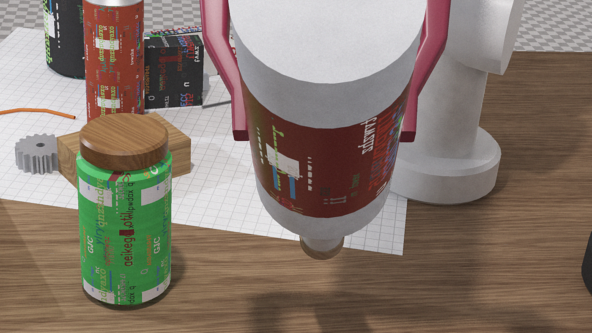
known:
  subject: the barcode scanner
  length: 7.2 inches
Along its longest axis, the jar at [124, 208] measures 5.3 inches.
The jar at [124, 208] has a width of 2.4 inches.
